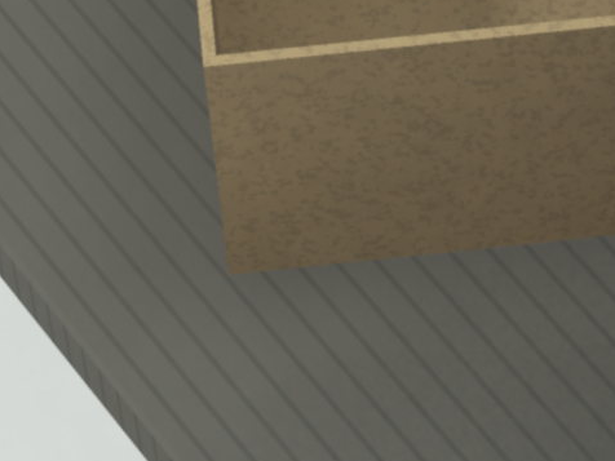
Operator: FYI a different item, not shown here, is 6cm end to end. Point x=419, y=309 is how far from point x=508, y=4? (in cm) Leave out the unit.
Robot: 15
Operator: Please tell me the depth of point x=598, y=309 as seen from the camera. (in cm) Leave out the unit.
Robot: 147
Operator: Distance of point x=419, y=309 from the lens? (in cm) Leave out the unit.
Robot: 148
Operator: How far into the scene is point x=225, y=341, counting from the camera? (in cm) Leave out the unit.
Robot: 147
